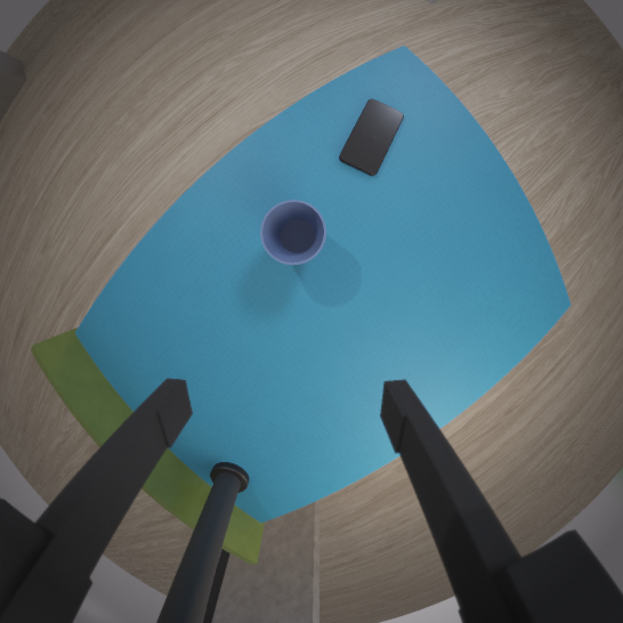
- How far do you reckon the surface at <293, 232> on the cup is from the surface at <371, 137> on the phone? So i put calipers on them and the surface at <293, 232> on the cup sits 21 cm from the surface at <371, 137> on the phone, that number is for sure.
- 21 cm
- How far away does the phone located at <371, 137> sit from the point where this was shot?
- 38.8 cm
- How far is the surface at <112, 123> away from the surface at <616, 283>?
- 329.8 cm
